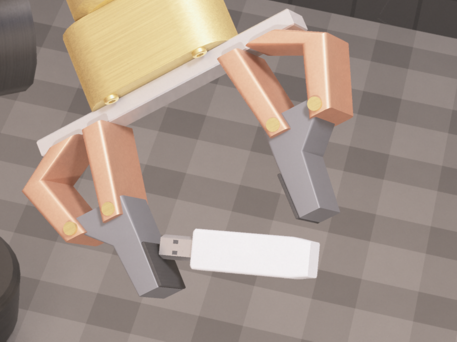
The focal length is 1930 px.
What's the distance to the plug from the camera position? about 615 mm
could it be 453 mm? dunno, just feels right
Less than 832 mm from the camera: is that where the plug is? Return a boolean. true
